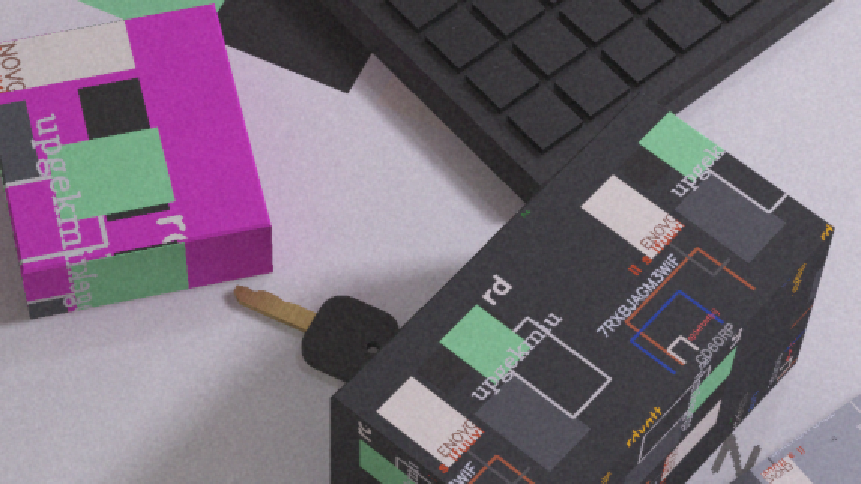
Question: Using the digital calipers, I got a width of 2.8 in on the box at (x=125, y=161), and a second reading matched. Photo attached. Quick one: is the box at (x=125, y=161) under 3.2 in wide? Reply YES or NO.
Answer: YES.

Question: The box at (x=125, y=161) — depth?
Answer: Depth: 32.3 in.

